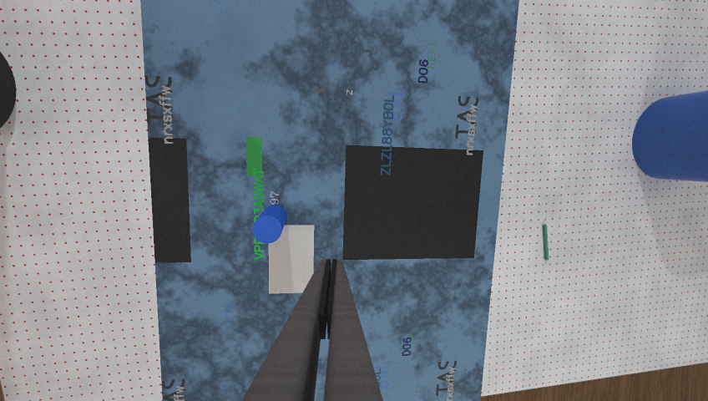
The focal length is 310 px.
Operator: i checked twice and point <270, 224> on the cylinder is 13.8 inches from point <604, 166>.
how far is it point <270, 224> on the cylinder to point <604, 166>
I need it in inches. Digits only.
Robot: 13.8
